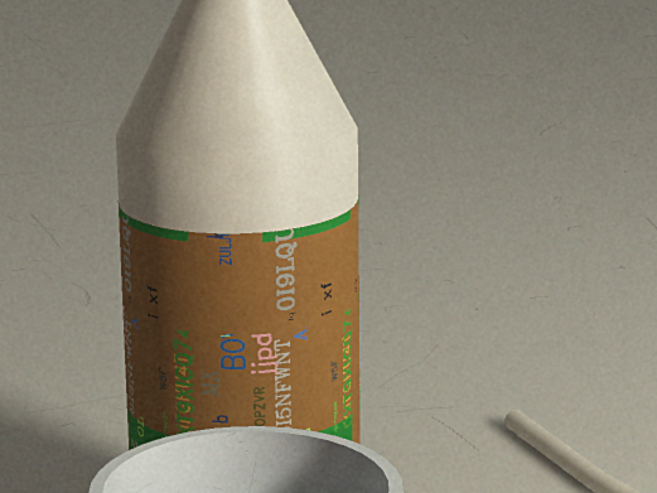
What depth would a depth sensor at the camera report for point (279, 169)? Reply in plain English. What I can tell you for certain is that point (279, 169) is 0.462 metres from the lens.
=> Seen from the camera, point (279, 169) lies at a depth of 0.462 metres.
